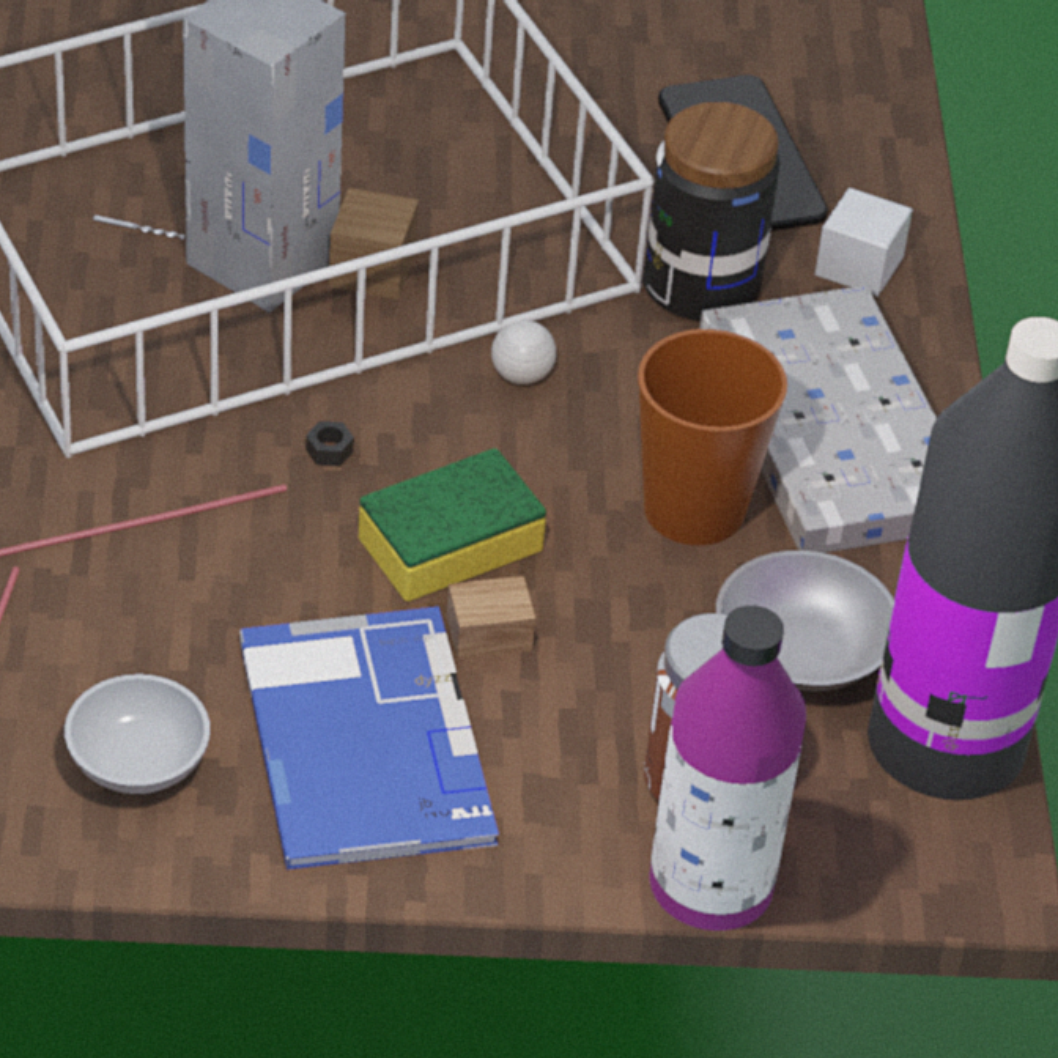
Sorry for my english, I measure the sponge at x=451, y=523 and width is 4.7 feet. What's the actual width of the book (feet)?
~0.4 feet
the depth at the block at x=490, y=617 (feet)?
~6.4 feet
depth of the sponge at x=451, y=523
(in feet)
~6.5 feet
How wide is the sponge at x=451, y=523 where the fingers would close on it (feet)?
It looks closer to 0.2 feet, so I'd double-check that 4.7 feet.
